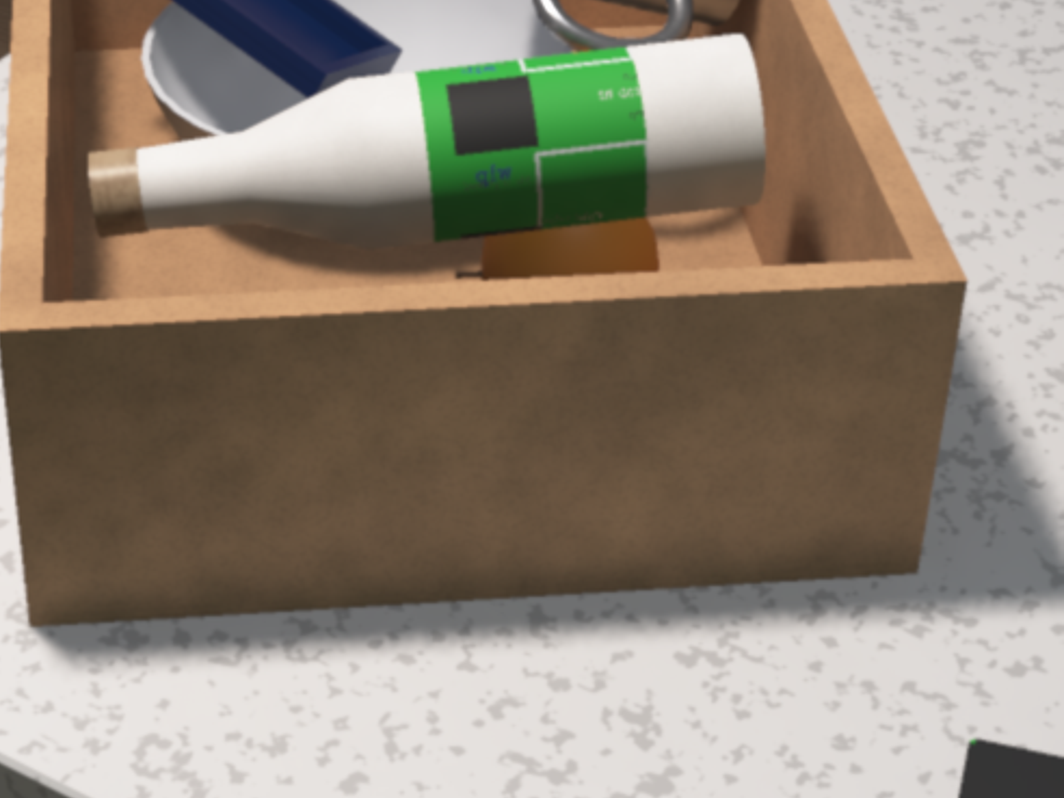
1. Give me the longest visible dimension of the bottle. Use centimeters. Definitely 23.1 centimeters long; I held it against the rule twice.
23.1
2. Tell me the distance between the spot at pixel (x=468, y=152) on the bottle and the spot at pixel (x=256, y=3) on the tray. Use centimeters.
22.7
